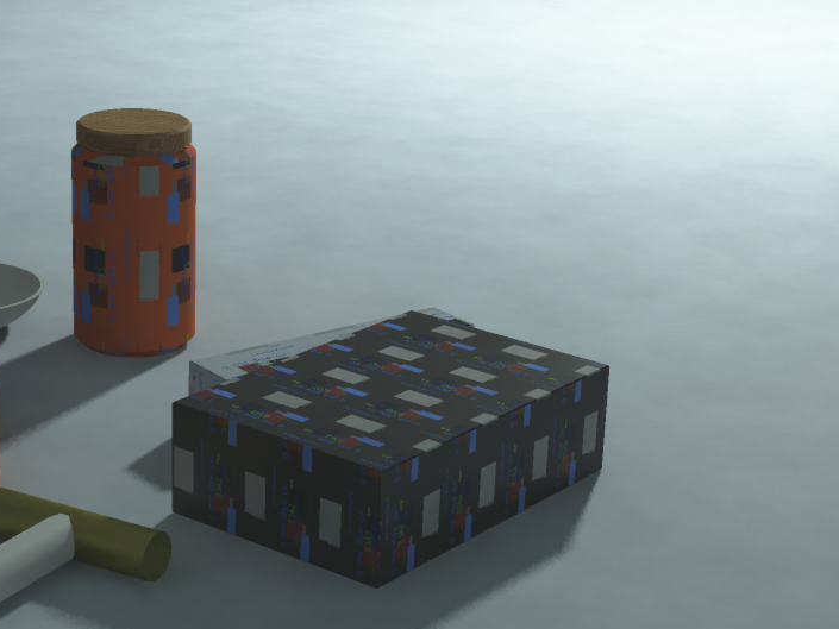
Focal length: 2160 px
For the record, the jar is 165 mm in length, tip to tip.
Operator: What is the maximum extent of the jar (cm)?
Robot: 16.5 cm
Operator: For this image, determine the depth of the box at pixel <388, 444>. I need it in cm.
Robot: 113 cm
